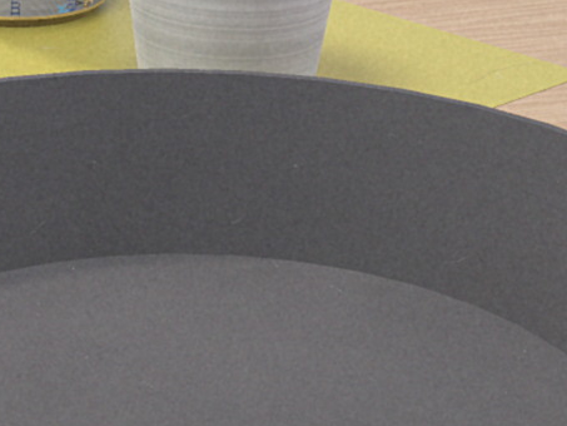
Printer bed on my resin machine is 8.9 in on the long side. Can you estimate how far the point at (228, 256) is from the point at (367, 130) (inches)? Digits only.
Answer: 1.9
